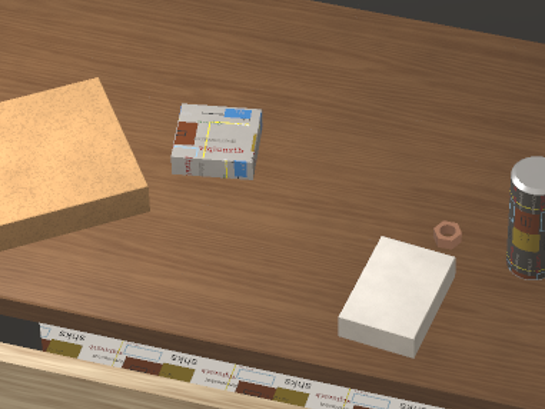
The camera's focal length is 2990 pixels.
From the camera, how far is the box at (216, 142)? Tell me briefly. That's 3.15 m.
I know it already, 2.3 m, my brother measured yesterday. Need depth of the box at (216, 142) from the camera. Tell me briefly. It's 2.3 m.
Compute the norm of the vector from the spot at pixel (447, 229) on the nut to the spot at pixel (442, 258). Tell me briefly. I get 0.05 m.
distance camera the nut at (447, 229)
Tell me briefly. The depth is 2.25 m.
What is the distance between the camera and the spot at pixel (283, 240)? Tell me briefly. That's 2.25 m.
